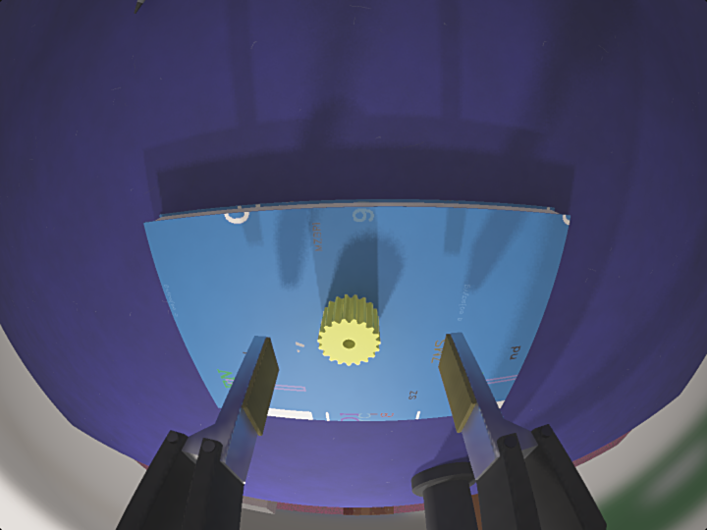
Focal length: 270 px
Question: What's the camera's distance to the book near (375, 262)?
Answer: Roughly 13 cm.

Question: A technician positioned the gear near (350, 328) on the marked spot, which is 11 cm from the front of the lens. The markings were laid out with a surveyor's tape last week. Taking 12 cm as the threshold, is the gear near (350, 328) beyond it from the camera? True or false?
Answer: false

